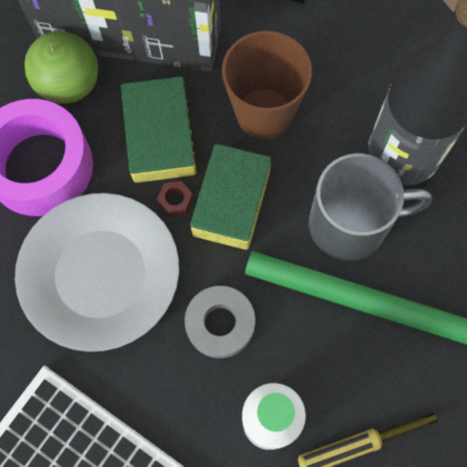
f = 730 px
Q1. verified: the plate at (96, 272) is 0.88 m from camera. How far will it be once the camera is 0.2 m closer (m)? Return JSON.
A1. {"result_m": 0.68}

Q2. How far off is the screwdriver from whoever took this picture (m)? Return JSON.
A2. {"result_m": 0.806}

